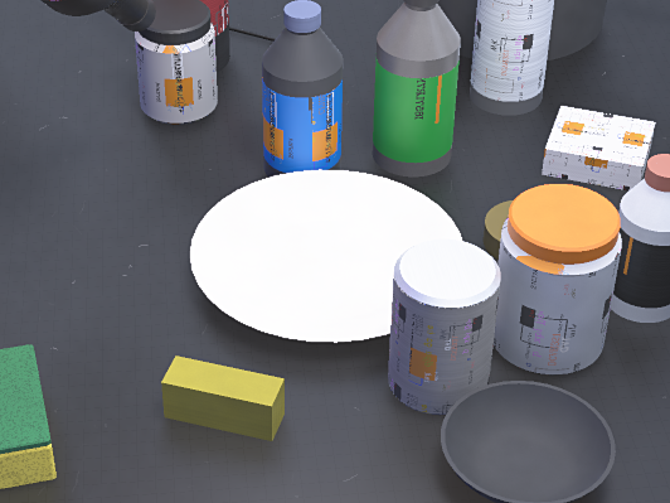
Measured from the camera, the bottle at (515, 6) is 1.32 m away.
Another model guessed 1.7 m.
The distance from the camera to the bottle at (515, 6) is 1.32 m.
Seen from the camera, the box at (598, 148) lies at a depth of 1.3 m.
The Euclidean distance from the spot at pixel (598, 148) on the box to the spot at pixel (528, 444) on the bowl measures 0.34 m.
